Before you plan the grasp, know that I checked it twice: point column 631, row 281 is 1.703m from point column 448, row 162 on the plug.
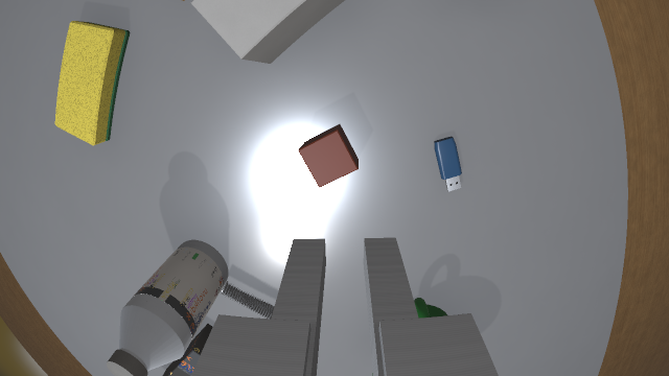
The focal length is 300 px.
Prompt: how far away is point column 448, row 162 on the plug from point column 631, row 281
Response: 1.703m.

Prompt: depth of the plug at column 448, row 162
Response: 0.231m.

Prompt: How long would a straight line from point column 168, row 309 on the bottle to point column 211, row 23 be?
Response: 0.203m.

